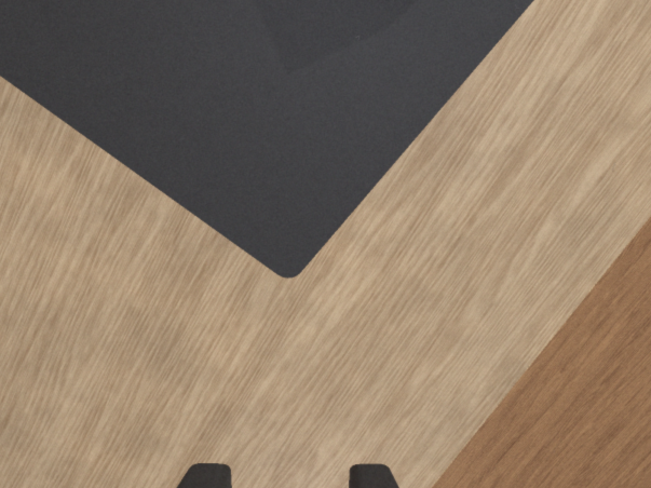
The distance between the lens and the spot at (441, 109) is 33.4 centimeters.
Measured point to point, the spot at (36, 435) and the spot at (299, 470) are 18.9 centimeters apart.
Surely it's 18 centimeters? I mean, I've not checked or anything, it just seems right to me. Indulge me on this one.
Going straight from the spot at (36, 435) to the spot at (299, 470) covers 18.9 centimeters.
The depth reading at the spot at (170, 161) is 34.7 centimeters.
